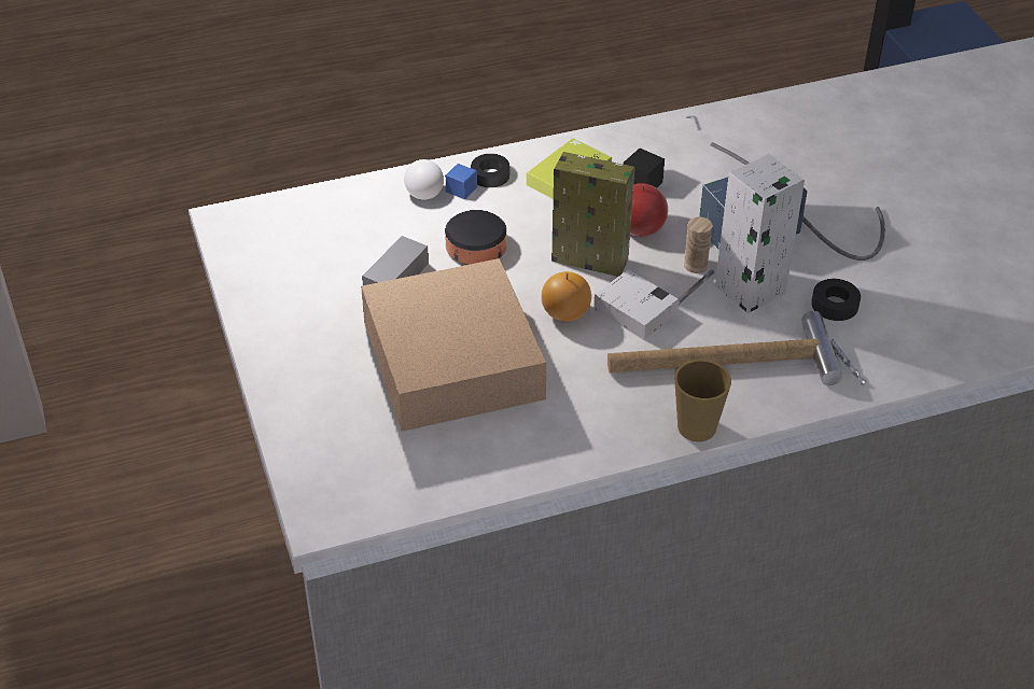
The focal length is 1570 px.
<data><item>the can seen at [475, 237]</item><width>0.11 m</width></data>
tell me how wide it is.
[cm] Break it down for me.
Physical size ≈ 11.0 cm (your figure)
So the width is 11.0 cm.
